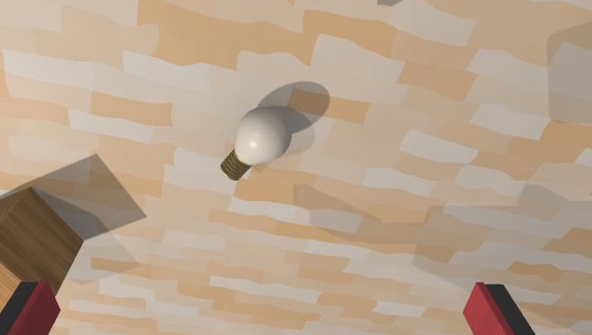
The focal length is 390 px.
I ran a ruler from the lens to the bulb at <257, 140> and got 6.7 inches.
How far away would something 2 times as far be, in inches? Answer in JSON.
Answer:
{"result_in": 13.4}
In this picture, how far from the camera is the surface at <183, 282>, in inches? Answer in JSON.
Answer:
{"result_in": 10.1}
